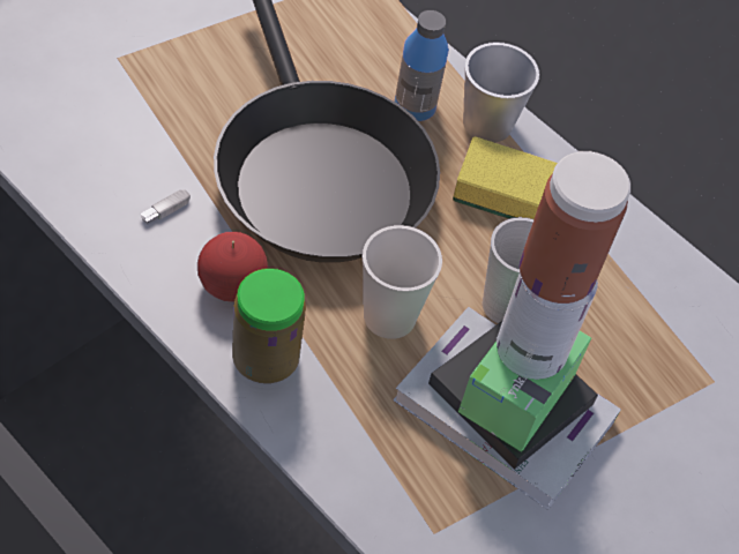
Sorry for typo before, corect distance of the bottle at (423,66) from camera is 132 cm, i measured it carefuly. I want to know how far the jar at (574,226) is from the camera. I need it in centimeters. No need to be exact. 93 cm.
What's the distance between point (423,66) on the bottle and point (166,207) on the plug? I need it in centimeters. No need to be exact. 28 cm.
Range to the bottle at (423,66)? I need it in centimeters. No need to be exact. 132 cm.
